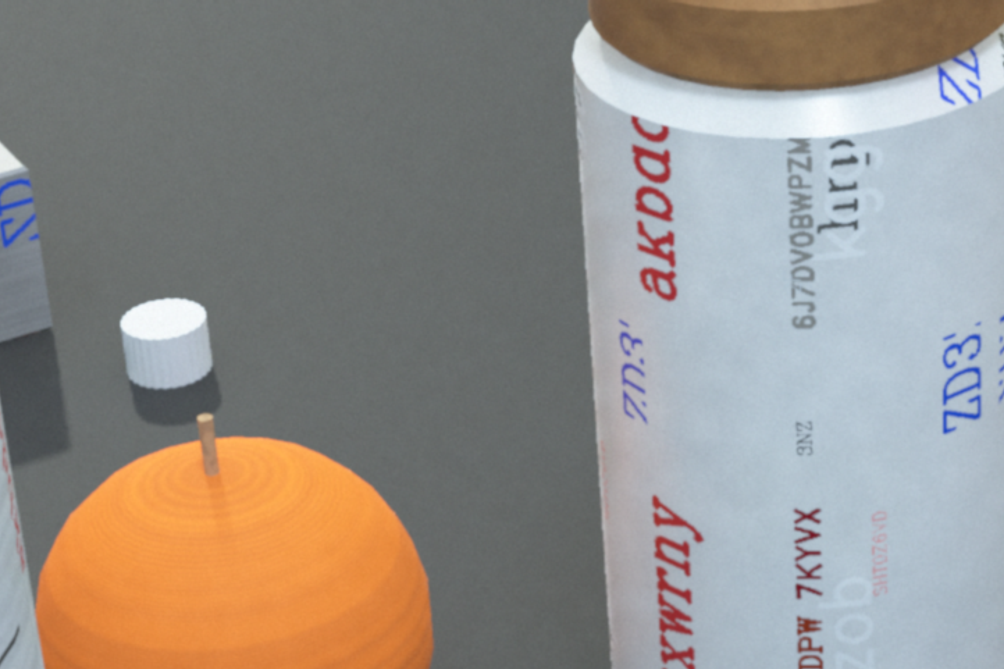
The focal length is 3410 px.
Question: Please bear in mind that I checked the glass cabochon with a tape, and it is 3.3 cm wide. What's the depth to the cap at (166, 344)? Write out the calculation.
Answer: True size ≈ 1.8 cm
Edges: (124, 350), (208, 338)
Apparent size = sqrt((208 - 124)^2 + (350 - 338)^2) = 85 px
Distance from the camera = focal length * true size / apparent size = 3410 * 1.8 / 85 = 72.2 cm
